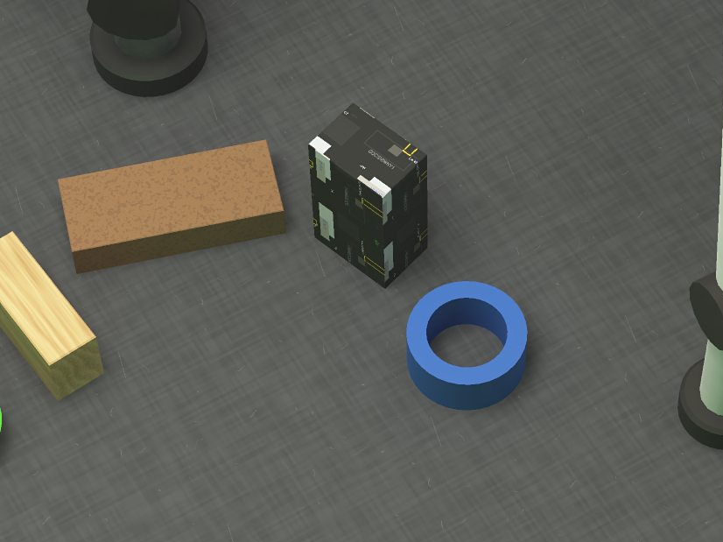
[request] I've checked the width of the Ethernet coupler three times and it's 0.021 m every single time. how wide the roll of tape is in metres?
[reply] 0.11
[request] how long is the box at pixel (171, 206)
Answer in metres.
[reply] 0.2
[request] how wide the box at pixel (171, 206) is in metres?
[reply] 0.09
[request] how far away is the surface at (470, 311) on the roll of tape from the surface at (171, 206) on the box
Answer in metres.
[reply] 0.31
